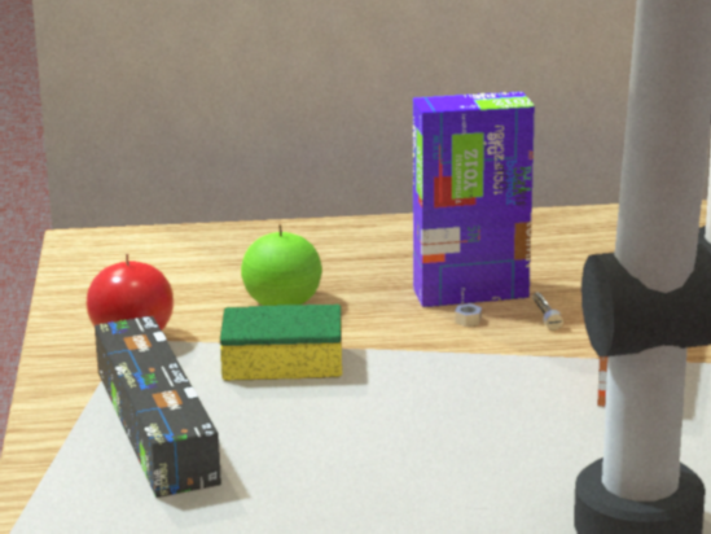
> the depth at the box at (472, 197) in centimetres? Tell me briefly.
It's 136 centimetres away.
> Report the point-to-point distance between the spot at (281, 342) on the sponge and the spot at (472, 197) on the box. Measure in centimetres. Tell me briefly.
approx 21 centimetres
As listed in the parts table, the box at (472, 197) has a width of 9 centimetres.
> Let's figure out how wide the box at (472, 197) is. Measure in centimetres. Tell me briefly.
9 centimetres
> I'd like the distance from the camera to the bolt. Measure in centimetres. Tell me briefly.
Depth: 129 centimetres.
